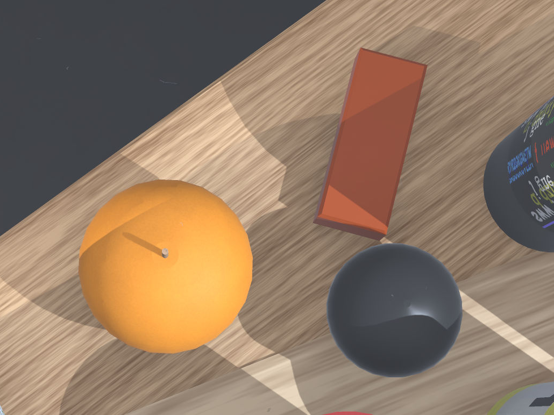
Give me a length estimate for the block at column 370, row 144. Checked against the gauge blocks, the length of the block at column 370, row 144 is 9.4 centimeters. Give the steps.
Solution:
True size: about 9.4 cm (from the question)
There's nothing to calculate: the length is 9.4 cm.
